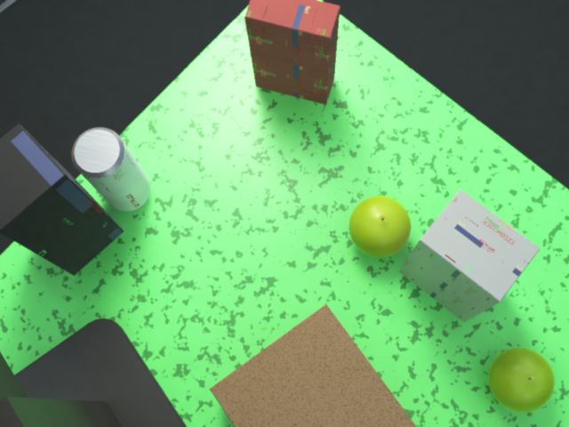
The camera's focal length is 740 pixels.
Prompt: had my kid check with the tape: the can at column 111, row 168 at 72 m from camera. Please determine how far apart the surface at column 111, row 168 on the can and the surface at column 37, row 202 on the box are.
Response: 10 cm

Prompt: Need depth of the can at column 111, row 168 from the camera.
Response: 72 m can't be right. It looks like about 72.3 cm.

